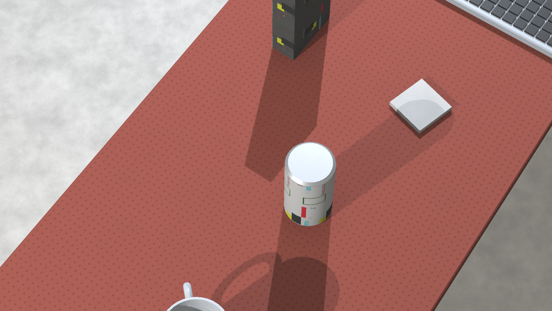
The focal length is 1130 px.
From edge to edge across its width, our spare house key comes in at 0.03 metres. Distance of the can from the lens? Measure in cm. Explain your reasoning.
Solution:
Actual size ≈ 6.4 cm
Opposite edges: (284, 183), (334, 184)
Size in the image = sqrt((334 - 284)^2 + (184 - 183)^2) = 50 px
Distance = focal length * actual size / size in the image = 1130 * 6.4 / 50 = 144.6 cm
